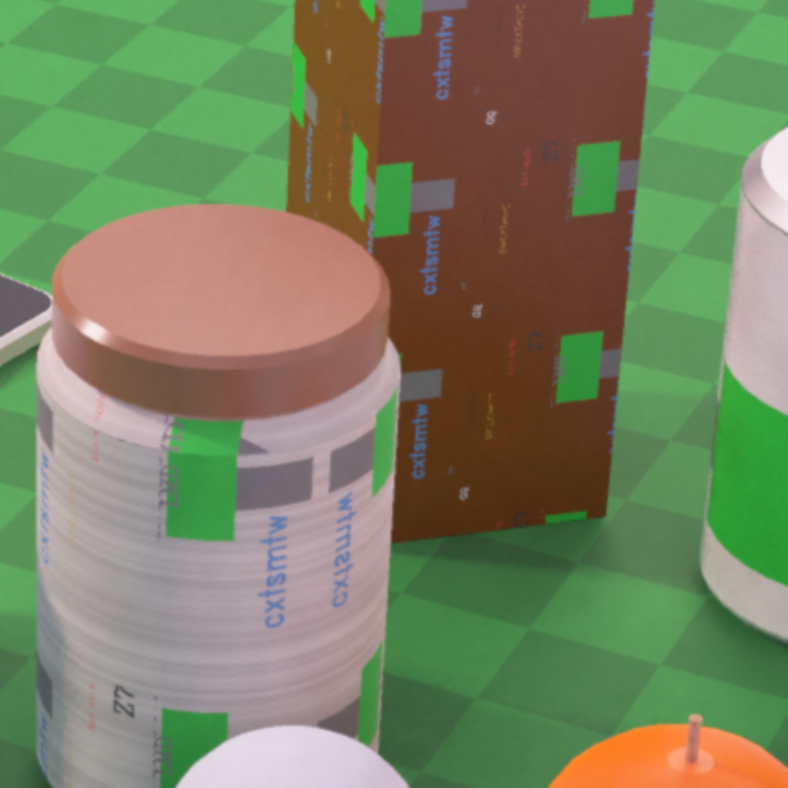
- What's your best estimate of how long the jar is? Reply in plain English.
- 11.4 cm or so.
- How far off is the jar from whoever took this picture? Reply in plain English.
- Roughly 77.7 cm from the viewpoint.
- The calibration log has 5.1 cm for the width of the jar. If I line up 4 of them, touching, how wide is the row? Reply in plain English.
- That comes to 20.4 cm.
